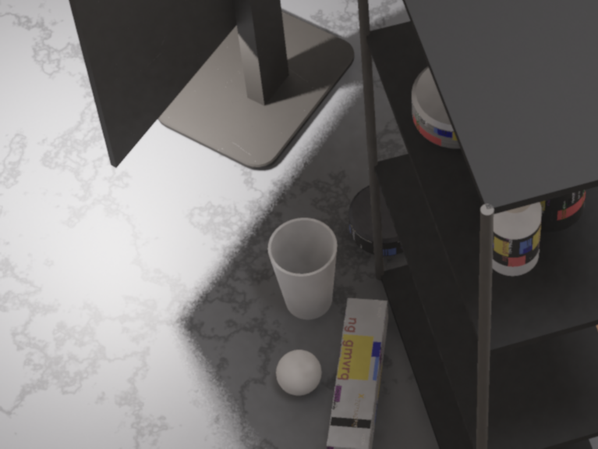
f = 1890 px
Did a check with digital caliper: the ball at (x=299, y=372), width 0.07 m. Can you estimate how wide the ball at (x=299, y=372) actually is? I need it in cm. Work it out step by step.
Real size: about 7.0 cm (from the question)
There's nothing to calculate: the width is 7.0 cm.
